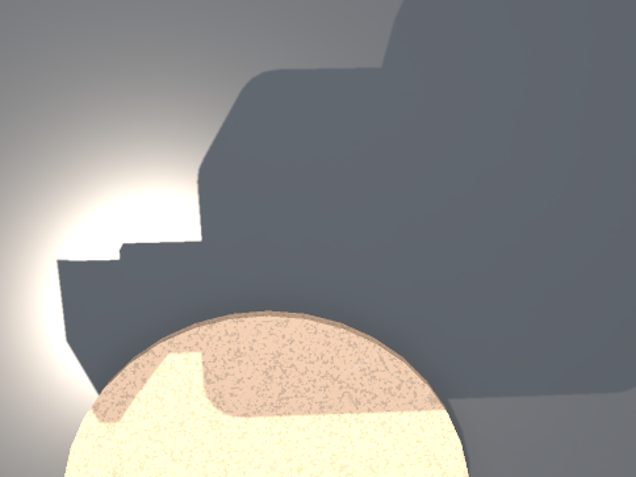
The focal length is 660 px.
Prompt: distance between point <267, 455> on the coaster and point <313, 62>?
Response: Roughly 9.6 centimeters in a straight line.

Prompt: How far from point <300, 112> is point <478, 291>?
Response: The distance is about 6.1 centimeters.

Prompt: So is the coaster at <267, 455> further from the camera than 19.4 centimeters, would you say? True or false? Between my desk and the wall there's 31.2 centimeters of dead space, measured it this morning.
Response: false

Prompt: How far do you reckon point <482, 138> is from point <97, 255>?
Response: The distance is about 9.4 centimeters.

